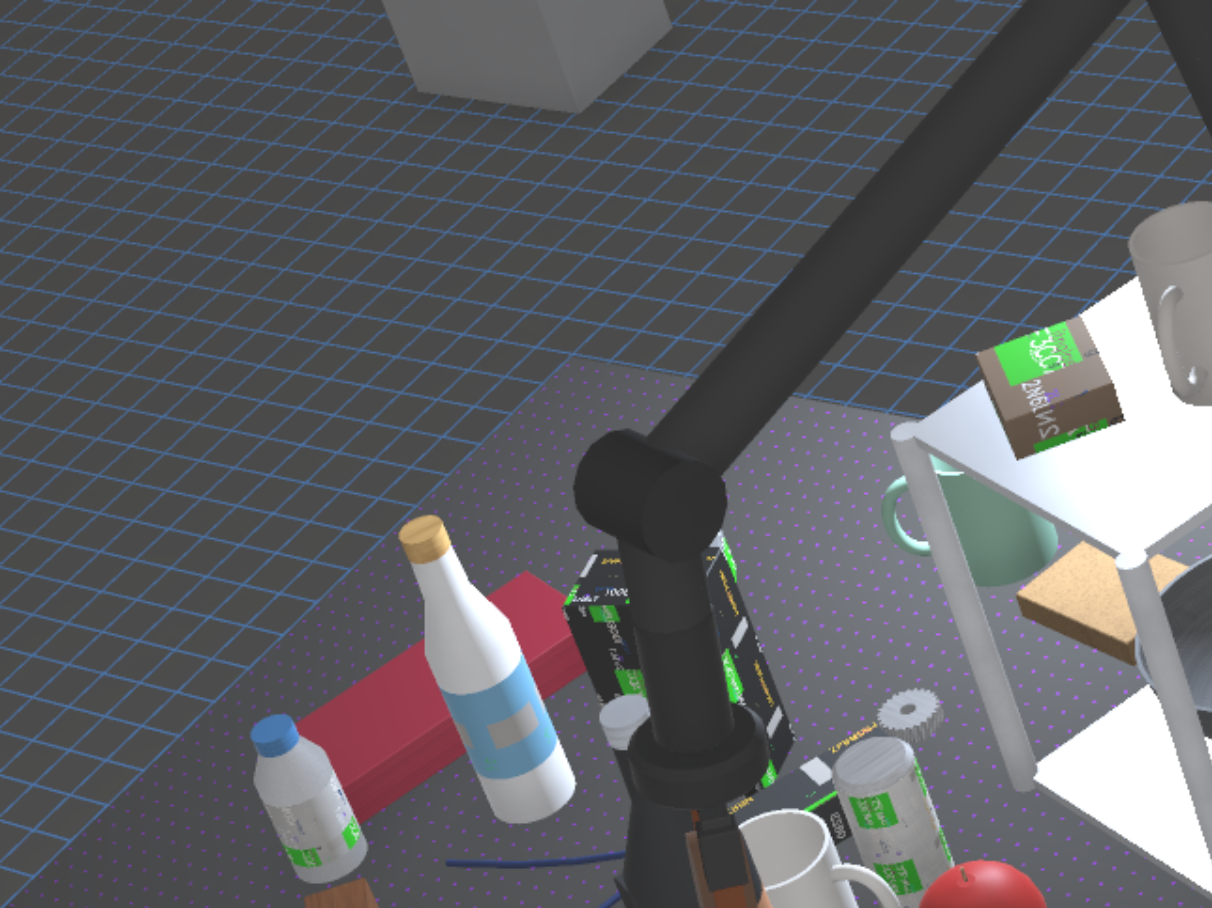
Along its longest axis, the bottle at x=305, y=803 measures 12 centimeters.
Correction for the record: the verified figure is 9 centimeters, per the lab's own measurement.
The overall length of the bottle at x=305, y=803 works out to 9 centimeters.
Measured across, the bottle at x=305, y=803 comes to 4 centimeters.
